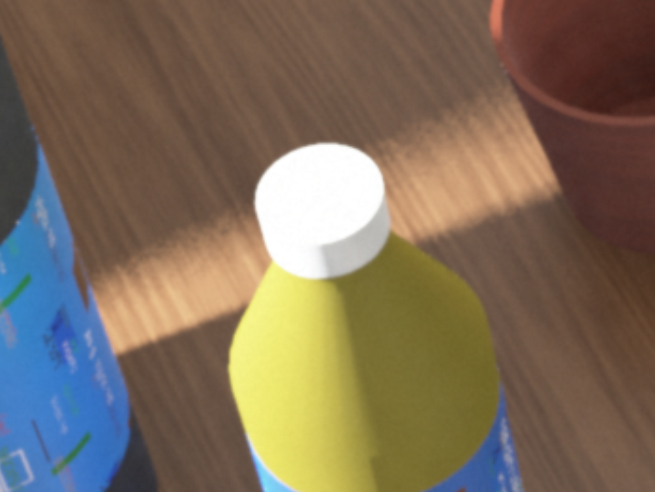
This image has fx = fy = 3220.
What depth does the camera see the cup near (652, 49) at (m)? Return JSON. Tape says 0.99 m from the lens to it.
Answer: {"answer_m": 0.99}
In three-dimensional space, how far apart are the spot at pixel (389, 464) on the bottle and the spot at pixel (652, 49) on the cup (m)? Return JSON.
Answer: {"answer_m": 0.262}
